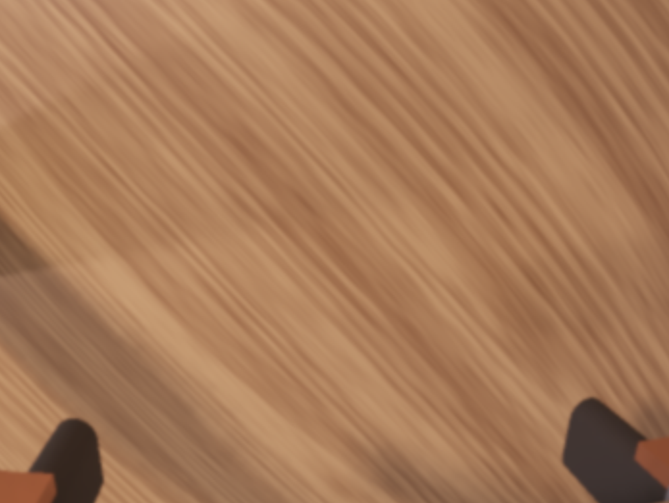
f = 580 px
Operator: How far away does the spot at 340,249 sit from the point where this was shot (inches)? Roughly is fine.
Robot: Approximately 6 inches.
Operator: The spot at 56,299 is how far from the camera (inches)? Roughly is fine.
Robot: The camera is 7 inches from the spot at 56,299.
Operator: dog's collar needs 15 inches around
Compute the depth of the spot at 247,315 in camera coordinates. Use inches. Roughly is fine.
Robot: The spot at 247,315 sits about 7 inches away.
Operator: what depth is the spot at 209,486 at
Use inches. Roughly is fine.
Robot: The spot at 209,486 sits about 8 inches away.
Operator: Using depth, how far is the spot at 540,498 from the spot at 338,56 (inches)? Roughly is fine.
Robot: I get 6 inches.
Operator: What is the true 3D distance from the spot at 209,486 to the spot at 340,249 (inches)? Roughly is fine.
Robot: Just about 4 inches.
